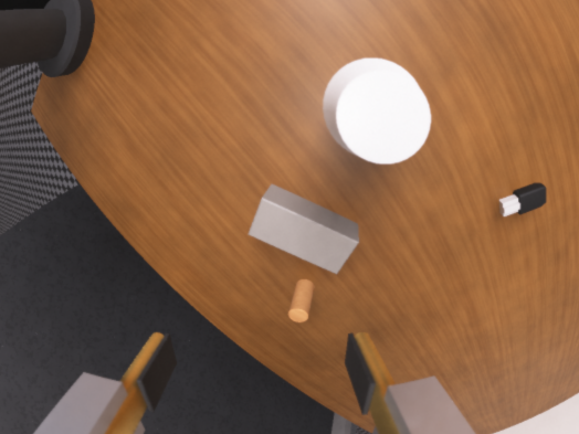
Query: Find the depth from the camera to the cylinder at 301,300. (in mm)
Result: ~208 mm.
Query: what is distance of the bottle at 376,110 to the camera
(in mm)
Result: ~75 mm.
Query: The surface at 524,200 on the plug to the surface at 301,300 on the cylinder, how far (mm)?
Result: ~195 mm.
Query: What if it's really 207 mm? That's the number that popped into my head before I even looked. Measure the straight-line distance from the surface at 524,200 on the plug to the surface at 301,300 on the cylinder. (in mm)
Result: ~195 mm.
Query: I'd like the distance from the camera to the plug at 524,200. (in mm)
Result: ~145 mm.
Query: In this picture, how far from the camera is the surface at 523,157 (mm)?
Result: ~142 mm.
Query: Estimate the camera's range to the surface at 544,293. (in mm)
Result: ~186 mm.
